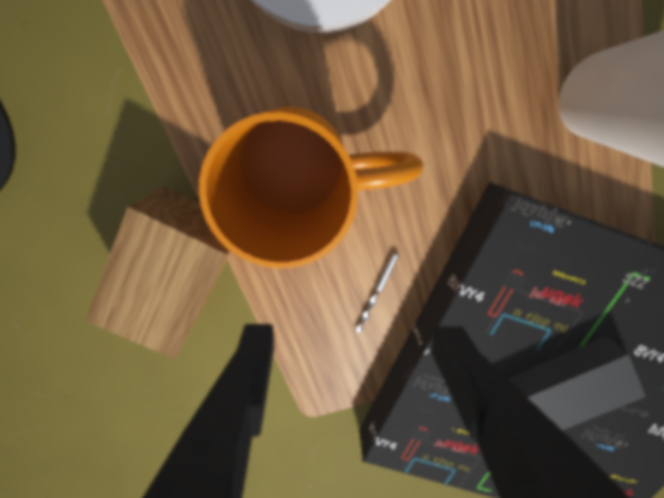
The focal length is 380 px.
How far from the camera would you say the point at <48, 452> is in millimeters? About 333 millimeters
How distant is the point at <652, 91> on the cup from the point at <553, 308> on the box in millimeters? About 138 millimeters
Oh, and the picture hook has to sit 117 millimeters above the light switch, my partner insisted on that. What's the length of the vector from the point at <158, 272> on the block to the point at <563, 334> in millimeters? About 259 millimeters
